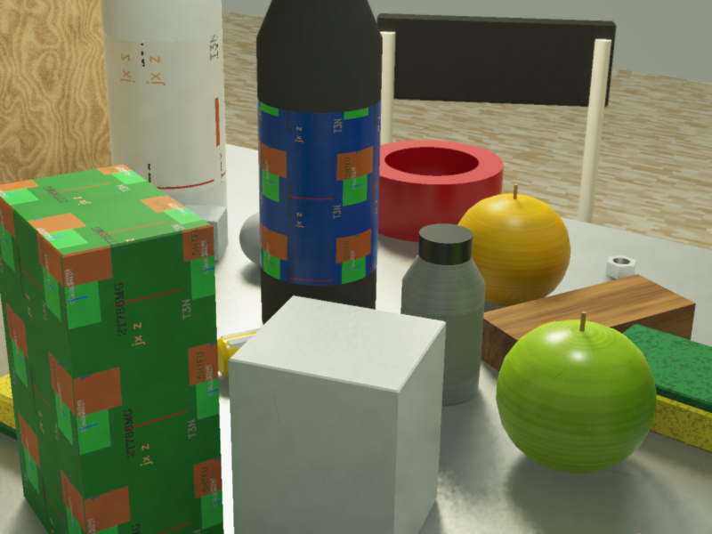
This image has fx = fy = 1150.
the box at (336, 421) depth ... 49 cm
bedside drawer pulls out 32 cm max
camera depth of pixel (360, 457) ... 49 cm
